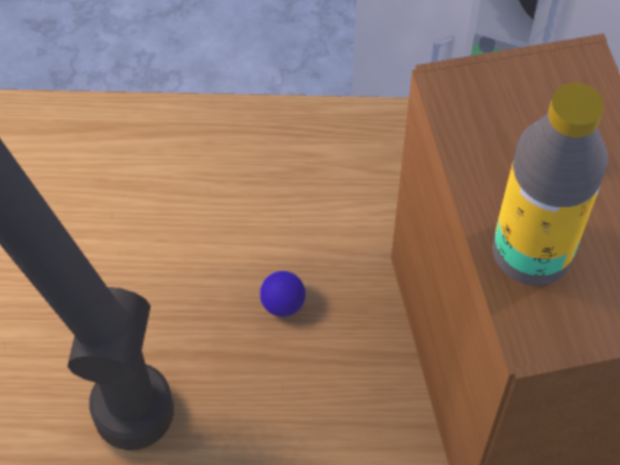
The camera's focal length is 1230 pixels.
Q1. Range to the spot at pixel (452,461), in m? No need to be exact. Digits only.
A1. 1.07

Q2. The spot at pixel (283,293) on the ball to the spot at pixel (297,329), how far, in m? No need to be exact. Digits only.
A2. 0.05

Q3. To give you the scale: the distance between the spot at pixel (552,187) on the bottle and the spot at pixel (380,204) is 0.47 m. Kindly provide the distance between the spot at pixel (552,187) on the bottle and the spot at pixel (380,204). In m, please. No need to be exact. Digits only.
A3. 0.47

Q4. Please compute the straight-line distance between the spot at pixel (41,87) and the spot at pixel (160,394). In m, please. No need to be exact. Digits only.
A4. 1.31

